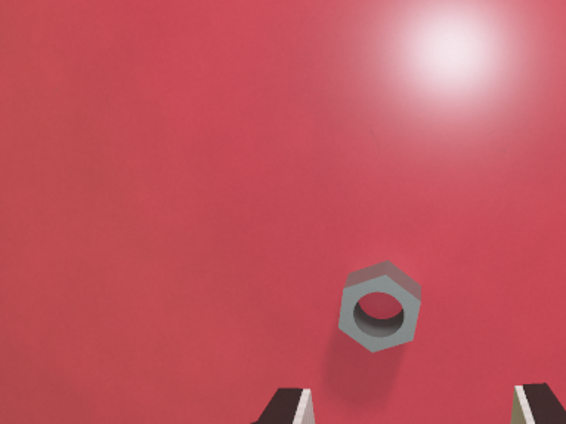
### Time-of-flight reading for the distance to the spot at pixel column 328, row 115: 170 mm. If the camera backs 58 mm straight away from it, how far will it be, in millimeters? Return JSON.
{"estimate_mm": 228}

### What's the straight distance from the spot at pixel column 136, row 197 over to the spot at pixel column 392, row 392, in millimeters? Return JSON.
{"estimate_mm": 126}

